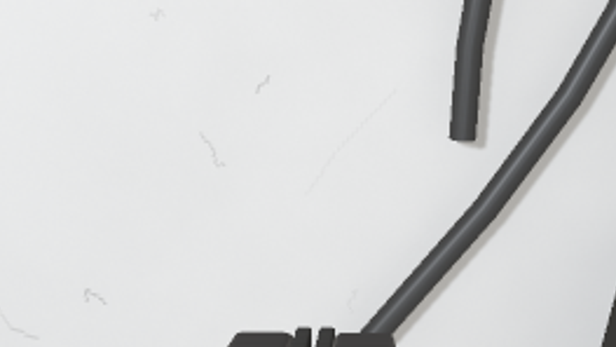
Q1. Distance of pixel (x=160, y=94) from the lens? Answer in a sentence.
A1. The range from the camera to pixel (x=160, y=94) is 19.9 centimetres.

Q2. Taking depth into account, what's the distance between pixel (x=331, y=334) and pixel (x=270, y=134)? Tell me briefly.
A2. Straight-line distance, pixel (x=331, y=334) to pixel (x=270, y=134): 10.7 centimetres.

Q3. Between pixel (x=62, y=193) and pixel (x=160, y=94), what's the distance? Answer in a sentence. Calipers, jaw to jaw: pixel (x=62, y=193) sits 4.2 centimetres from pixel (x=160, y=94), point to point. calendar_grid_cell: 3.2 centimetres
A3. The direct distance between pixel (x=62, y=193) and pixel (x=160, y=94) works out to 4.2 centimetres.

